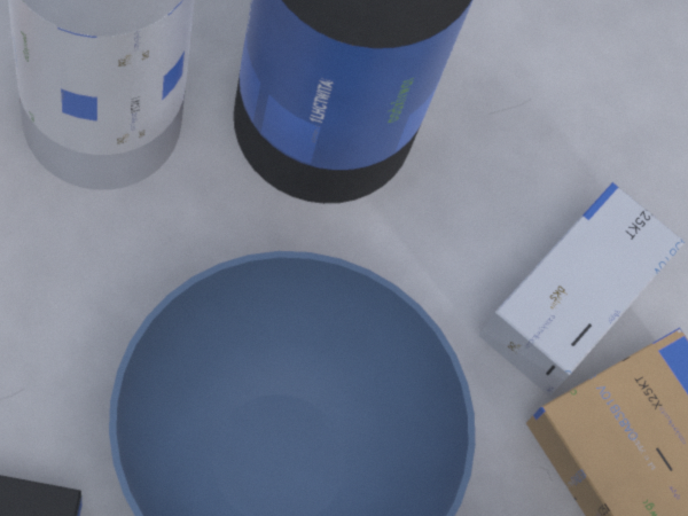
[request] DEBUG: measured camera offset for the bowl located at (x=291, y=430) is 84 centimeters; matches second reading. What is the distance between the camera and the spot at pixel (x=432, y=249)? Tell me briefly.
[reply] It's 89.1 centimeters away.
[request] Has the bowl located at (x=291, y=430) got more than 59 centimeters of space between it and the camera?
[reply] Yes
